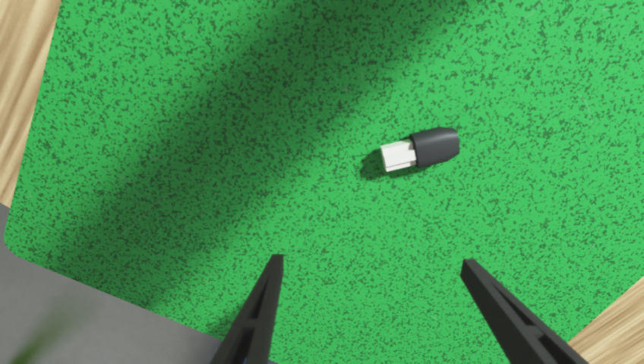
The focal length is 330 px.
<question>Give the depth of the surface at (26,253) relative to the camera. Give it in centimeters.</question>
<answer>Estimated at 19.3 cm.</answer>
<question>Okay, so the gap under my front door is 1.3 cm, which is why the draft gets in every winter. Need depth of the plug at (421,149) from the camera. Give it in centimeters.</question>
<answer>Depth: 15.5 cm.</answer>
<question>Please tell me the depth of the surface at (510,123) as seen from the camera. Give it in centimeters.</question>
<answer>16.3 cm.</answer>
